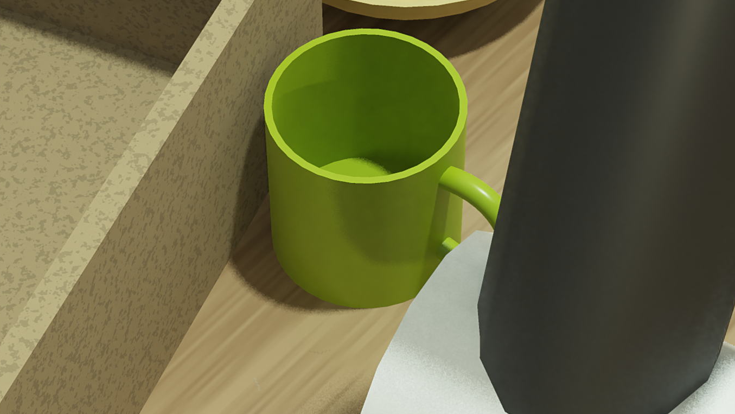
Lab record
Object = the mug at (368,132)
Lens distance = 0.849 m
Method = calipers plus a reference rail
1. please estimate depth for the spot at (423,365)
0.613 m
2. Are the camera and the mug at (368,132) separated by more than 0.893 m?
no
